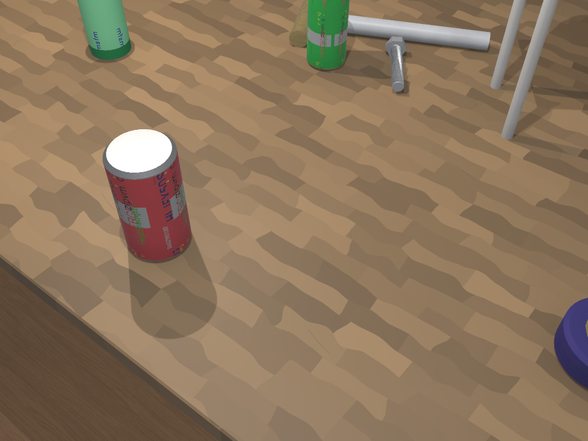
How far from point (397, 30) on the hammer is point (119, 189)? 0.505 metres
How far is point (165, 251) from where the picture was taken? 0.639 metres
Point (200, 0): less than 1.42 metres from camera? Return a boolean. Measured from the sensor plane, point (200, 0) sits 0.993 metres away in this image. true
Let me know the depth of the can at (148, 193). 0.577 metres
